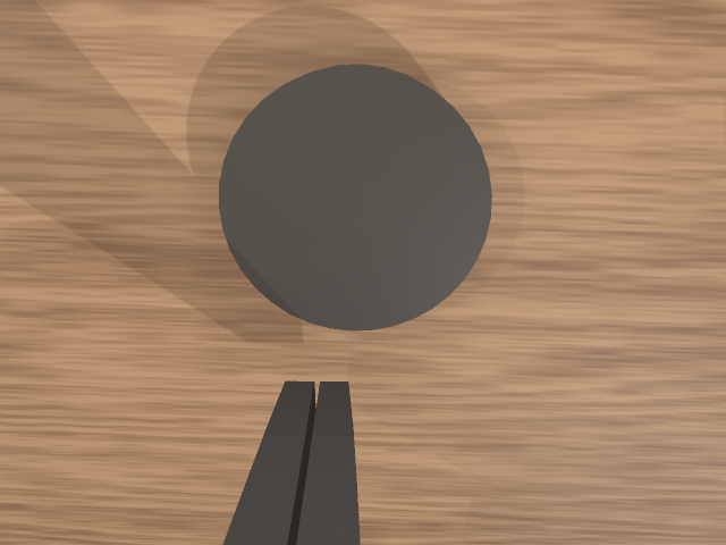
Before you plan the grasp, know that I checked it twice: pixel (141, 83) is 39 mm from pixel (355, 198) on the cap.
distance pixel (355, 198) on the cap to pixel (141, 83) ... 39 mm
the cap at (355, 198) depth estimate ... 79 mm
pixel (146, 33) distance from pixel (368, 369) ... 70 mm
